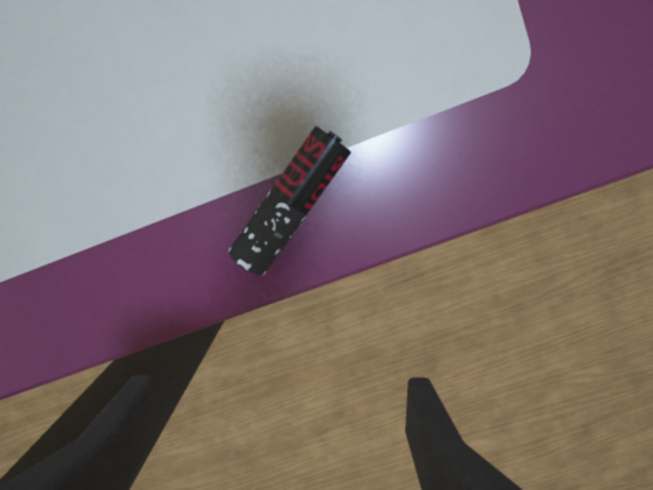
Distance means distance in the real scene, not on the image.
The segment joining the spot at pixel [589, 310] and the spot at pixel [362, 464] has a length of 601 mm.
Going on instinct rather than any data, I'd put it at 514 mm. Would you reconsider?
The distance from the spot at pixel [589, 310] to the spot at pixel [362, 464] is 601 mm.
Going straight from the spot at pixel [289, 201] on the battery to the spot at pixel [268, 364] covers 1008 mm.
